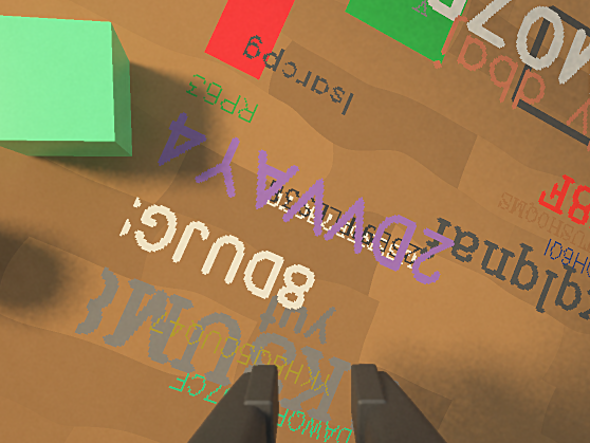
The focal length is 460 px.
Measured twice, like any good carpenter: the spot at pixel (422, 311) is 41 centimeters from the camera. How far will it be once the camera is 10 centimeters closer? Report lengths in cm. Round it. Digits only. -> 31
